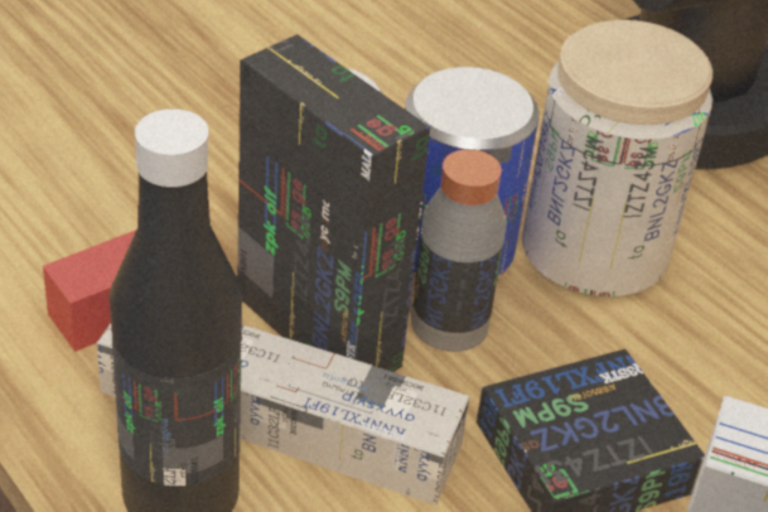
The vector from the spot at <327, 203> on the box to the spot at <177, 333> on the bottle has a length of 13.5 cm.
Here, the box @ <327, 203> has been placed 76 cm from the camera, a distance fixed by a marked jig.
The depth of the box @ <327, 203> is 76 cm.
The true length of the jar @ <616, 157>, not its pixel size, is 15.8 cm.
